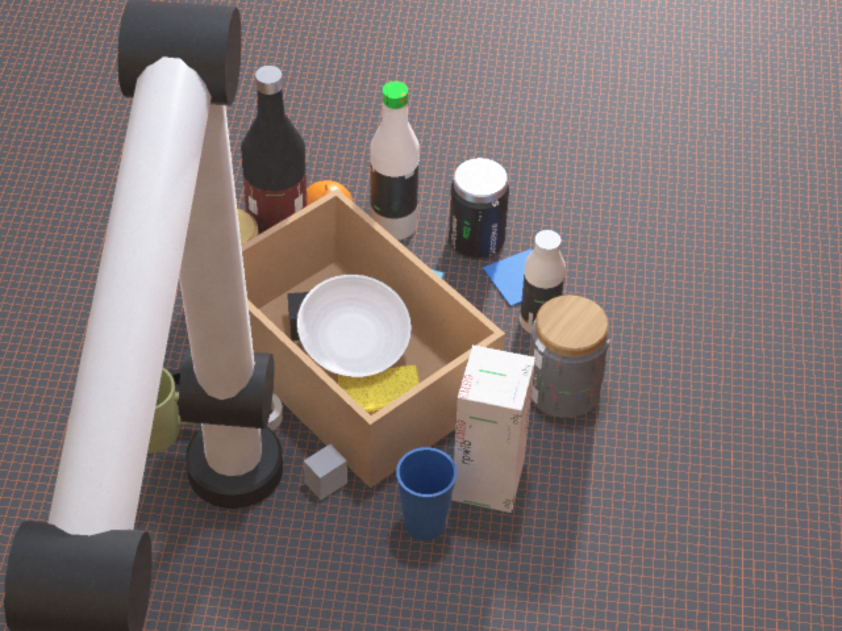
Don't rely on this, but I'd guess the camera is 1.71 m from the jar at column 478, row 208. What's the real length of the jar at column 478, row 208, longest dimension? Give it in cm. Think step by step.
Depth ≈ 226.0 cm
Edge pixels: (476, 257), (481, 160)
Apparent size = √((481 − 476)² + (257 − 160)²) = 97 px
Focal length ≈ 1810 px
Real size = depth × apparent size / focal length = 226.0 × 97 / 1810 = 12.1 cm
